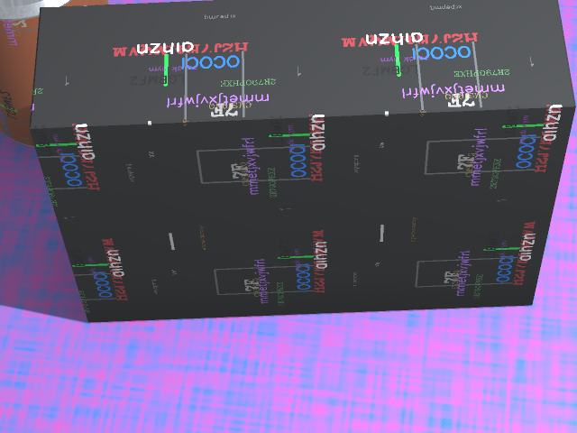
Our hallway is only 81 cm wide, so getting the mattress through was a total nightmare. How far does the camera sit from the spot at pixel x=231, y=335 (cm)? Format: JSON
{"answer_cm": 69.5}
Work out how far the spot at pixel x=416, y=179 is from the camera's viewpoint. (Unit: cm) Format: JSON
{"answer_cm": 60.6}
